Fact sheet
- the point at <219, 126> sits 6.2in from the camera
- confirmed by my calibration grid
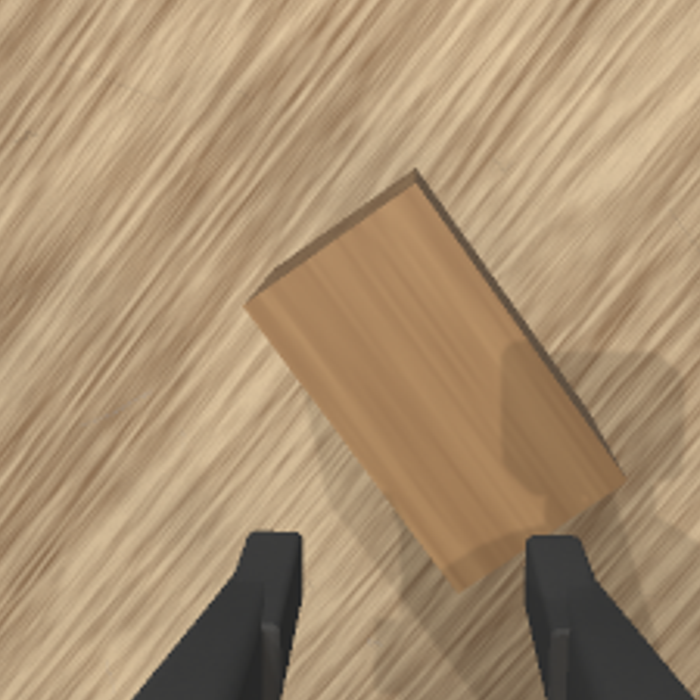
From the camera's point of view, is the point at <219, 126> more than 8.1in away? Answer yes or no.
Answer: No.
